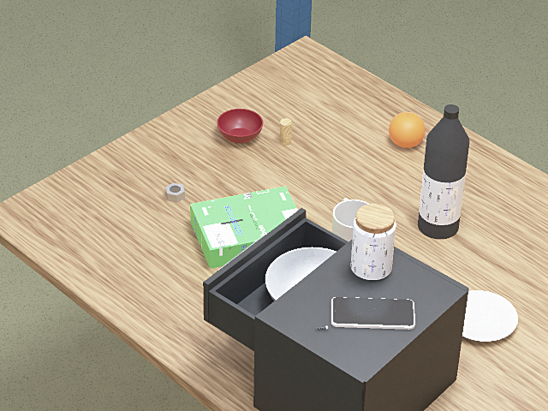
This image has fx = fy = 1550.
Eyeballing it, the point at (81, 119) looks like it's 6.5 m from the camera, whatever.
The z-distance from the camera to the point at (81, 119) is 5 m.
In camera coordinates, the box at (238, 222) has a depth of 3.2 m.
